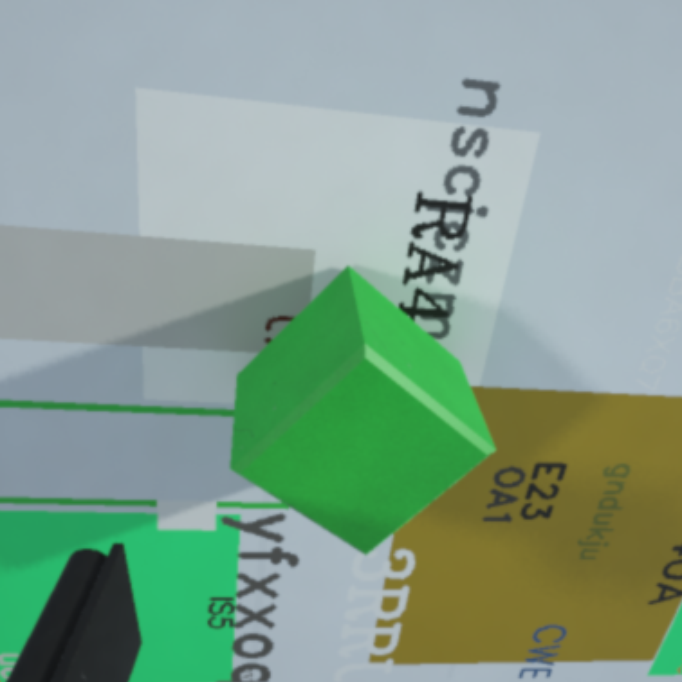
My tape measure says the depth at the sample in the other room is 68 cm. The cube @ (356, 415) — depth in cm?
14 cm

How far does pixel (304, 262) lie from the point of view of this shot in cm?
16.4 cm

